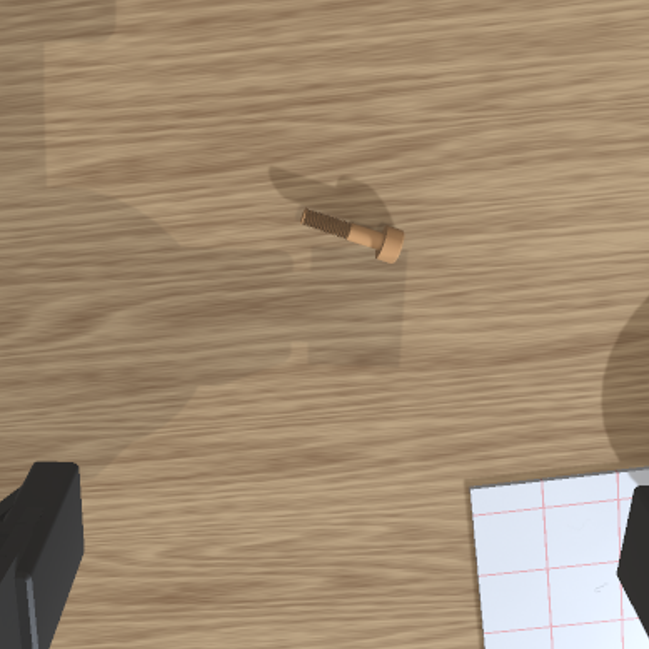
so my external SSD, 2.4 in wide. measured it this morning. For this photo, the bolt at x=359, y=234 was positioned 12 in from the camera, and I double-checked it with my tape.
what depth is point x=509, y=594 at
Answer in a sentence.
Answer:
The depth is 14.7 in.
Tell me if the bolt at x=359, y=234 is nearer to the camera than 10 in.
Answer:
No
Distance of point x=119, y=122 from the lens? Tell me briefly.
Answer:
11.7 in.
